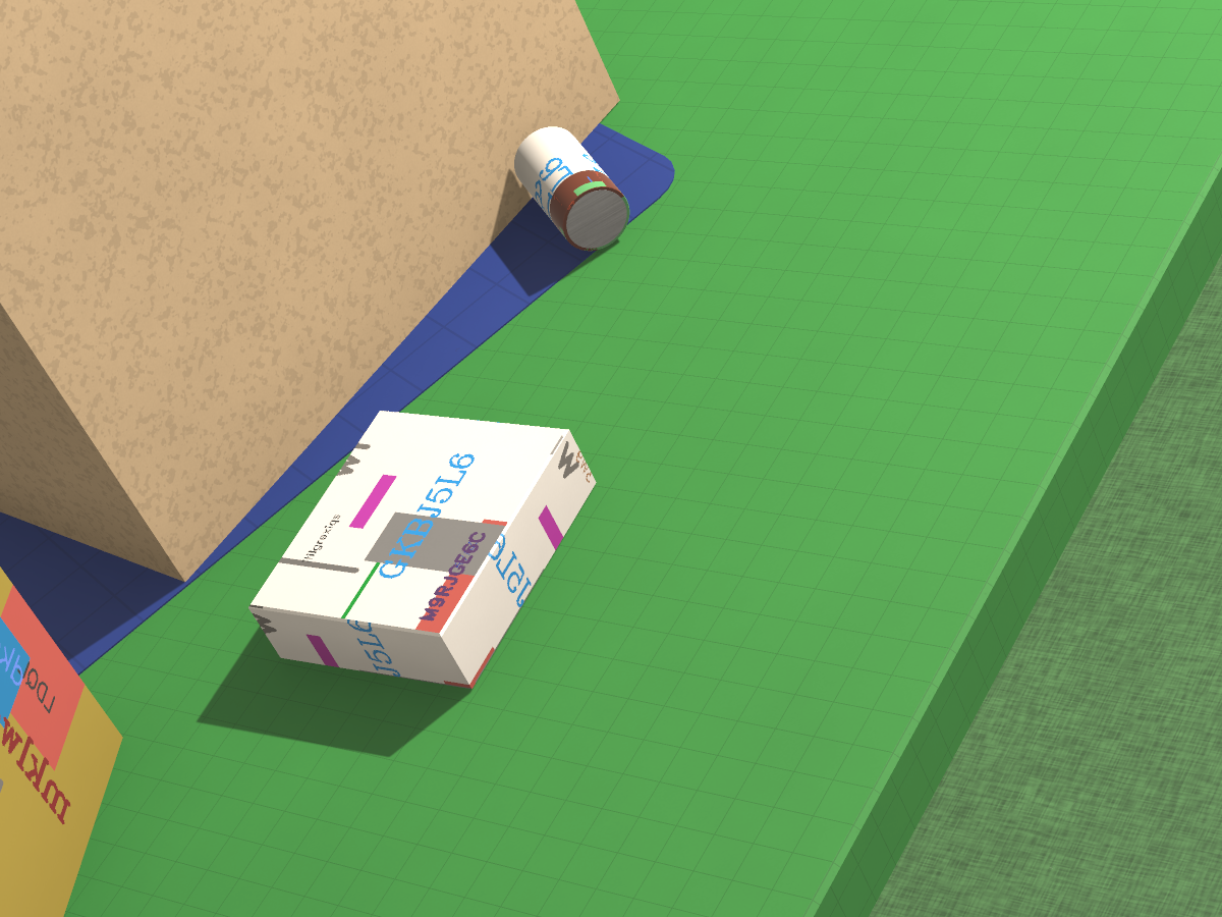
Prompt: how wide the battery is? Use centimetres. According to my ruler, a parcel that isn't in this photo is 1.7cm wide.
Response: 2.6cm.

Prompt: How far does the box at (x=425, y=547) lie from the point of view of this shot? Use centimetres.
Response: 95.3cm.

